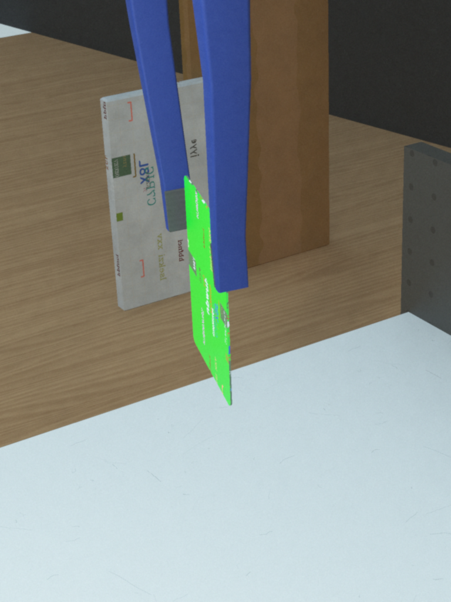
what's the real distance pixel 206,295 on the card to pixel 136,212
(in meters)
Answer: approx. 2.2 m
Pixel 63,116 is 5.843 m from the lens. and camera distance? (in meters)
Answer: 5.843 m
